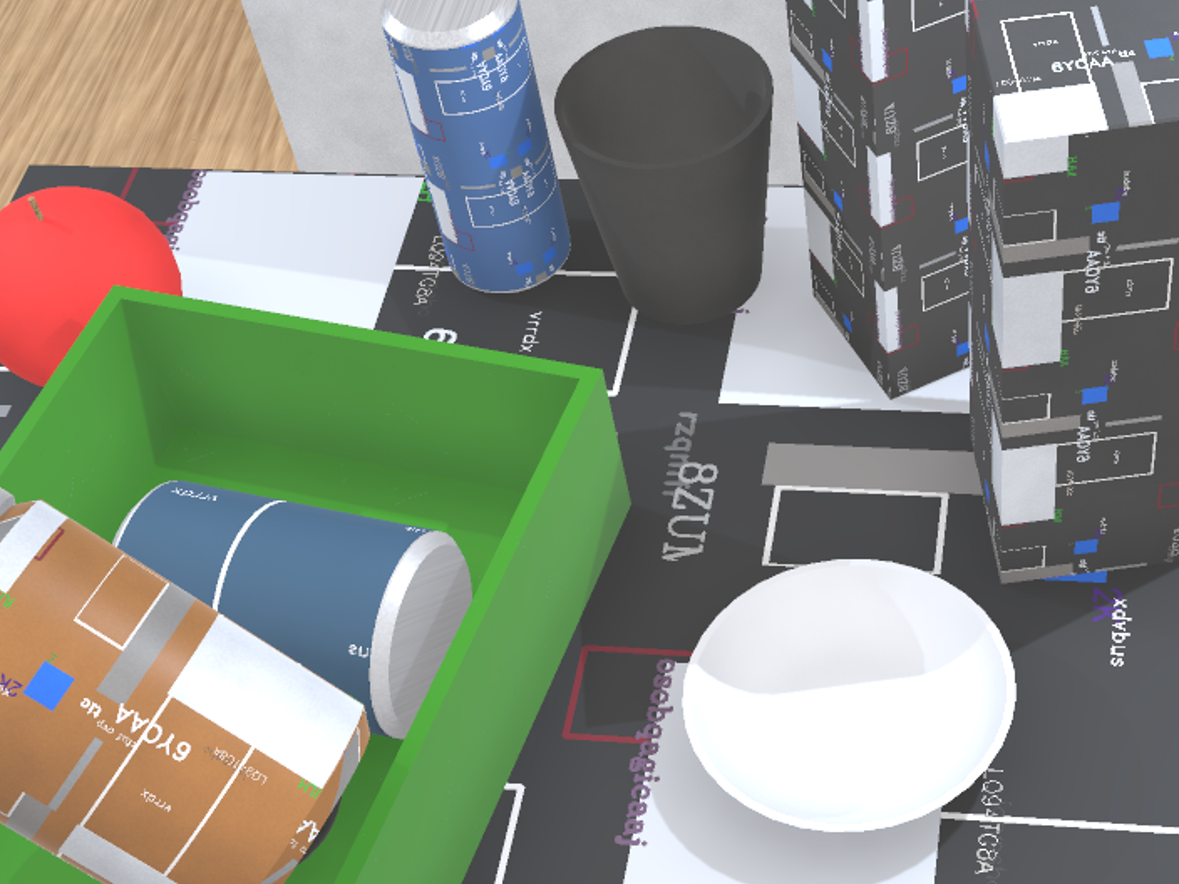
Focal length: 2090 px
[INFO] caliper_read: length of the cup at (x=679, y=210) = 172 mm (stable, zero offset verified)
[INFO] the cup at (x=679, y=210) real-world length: 172 mm.
